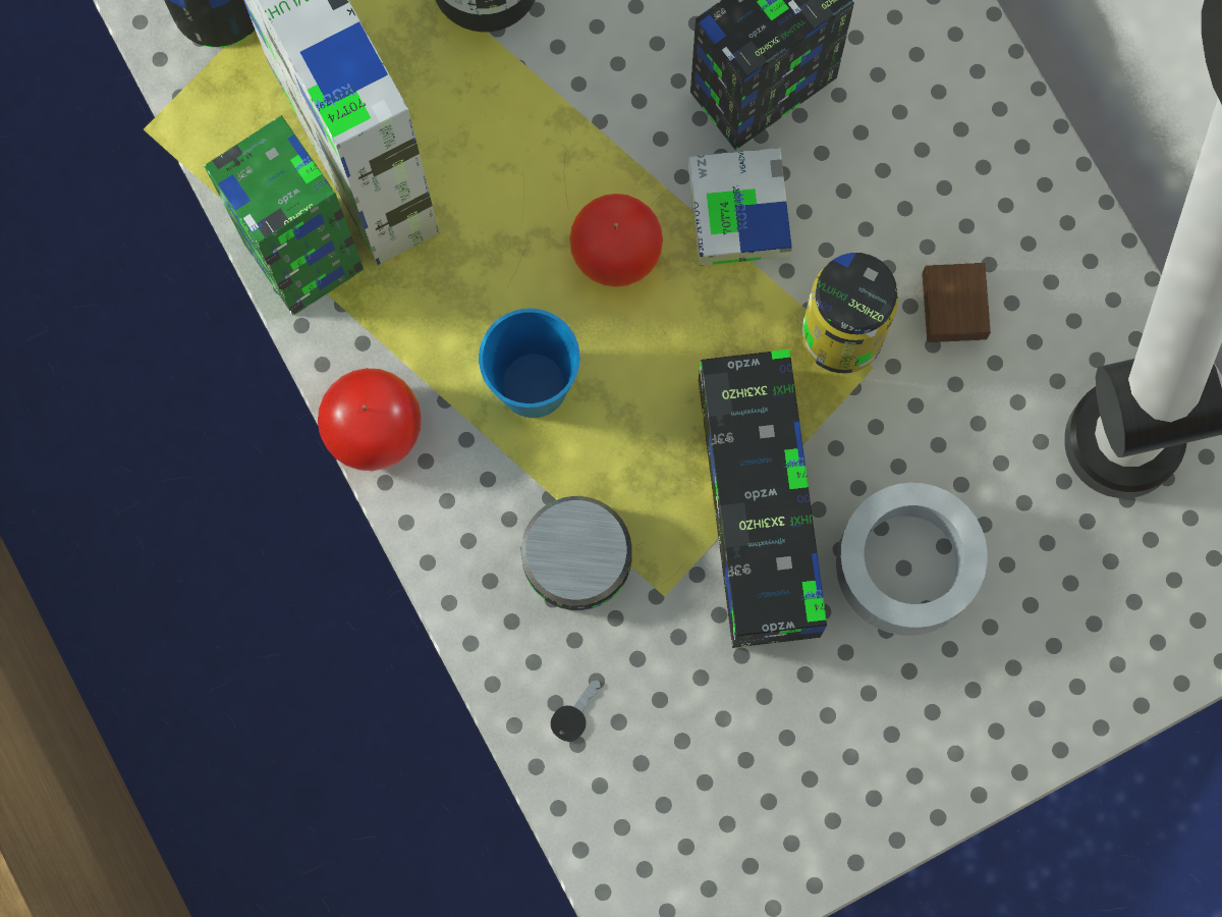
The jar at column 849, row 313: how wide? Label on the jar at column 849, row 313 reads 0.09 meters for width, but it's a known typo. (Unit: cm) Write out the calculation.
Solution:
Distance ≈ 197.7 cm
Endpoints: (809, 302), (891, 324)
Apparent span = √((891 − 809)² + (324 − 302)²) = 85 px
Focal length ≈ 2670 px
Real span = distance × apparent span ÷ focal length = 197.7 × 85 ÷ 2670 = 6.3 cm
